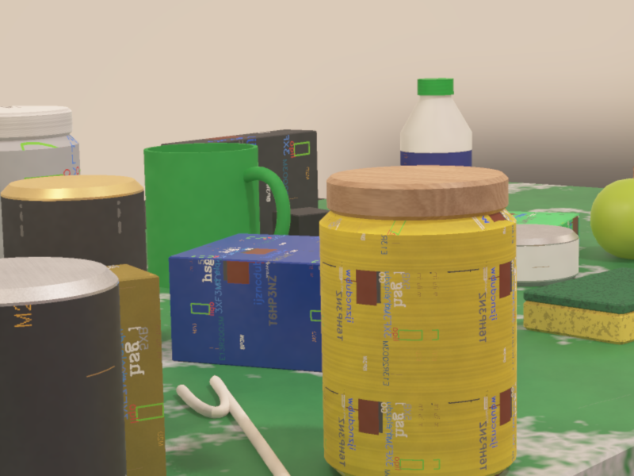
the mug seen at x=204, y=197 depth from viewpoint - 108.1 cm
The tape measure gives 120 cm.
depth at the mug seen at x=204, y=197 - 120 cm
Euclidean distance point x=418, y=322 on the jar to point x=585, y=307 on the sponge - 35.2 cm
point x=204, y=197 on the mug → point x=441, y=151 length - 24.4 cm
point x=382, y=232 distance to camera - 66.5 cm
